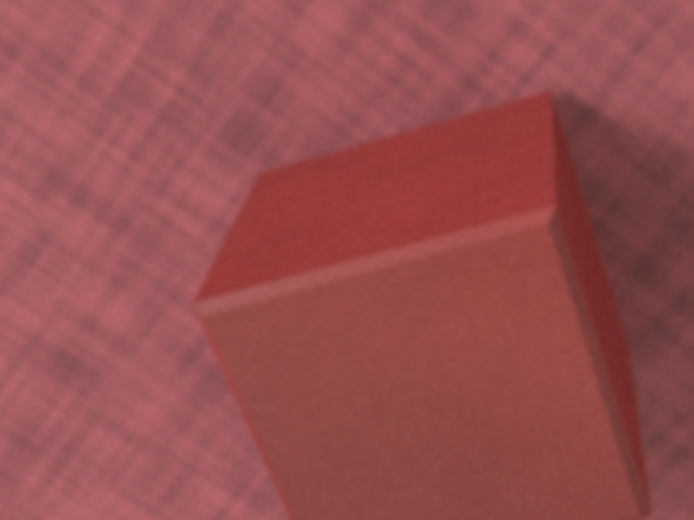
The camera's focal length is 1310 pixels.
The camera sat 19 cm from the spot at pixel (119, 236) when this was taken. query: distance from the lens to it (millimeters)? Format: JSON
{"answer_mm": 190}
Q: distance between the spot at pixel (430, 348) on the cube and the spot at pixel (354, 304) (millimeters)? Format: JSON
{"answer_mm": 10}
